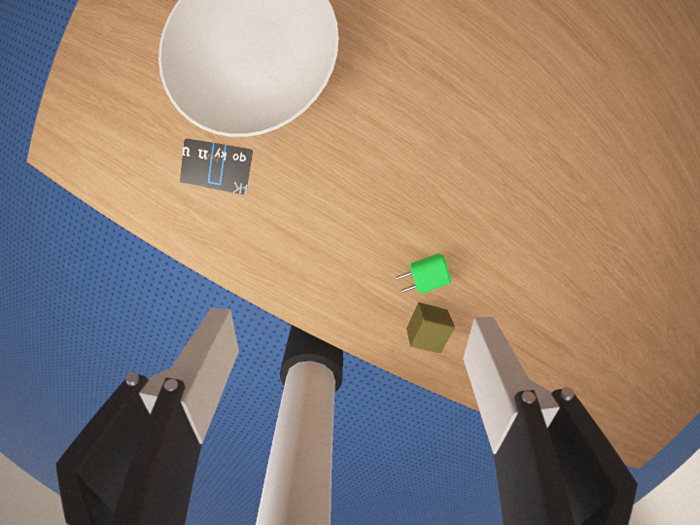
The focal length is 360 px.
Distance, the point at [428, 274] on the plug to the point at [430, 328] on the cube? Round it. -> roughly 7cm
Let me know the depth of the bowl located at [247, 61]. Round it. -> 33cm, roughly.
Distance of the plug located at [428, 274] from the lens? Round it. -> The plug located at [428, 274] sits about 40cm away.
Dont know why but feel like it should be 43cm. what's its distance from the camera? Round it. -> Somewhere near 40cm.
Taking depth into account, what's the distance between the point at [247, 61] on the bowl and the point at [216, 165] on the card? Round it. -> approx 12cm
